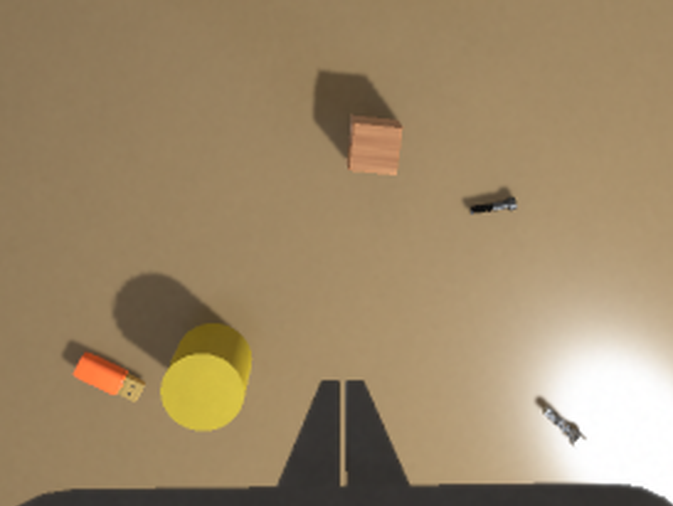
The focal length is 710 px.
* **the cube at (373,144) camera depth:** 362 millimeters
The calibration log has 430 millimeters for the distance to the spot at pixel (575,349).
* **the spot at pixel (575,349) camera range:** 430 millimeters
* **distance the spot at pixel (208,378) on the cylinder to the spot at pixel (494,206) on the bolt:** 181 millimeters
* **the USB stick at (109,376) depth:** 422 millimeters
